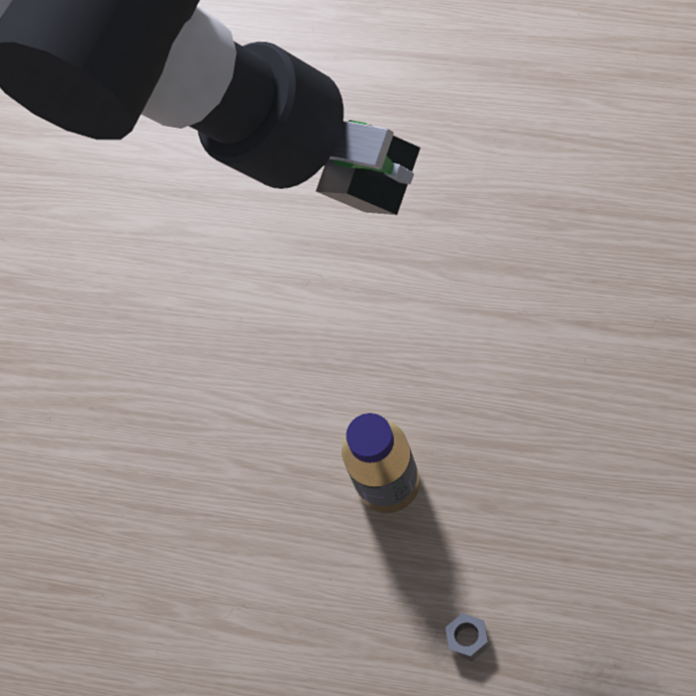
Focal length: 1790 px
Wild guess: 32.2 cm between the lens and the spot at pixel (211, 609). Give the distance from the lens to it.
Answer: 122.4 cm
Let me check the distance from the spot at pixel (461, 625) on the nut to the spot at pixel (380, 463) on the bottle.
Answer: 12.1 cm
